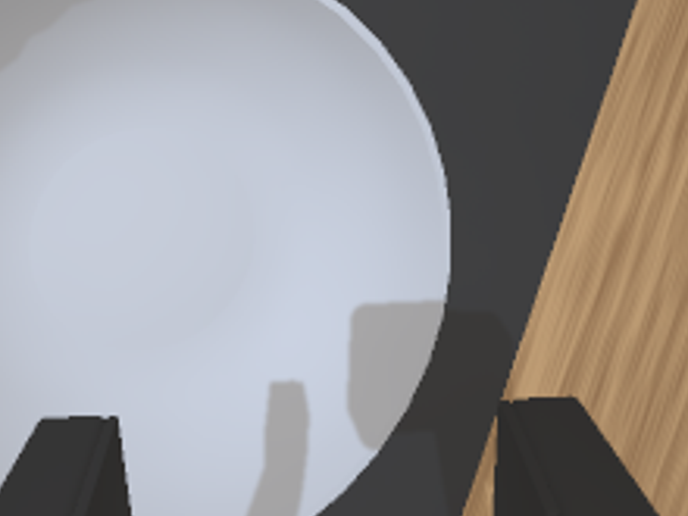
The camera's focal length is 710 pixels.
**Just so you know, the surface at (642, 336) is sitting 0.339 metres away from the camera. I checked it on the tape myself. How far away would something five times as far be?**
It works out to 1.695 metres.

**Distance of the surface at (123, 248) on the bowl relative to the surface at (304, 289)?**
I get 0.063 metres.

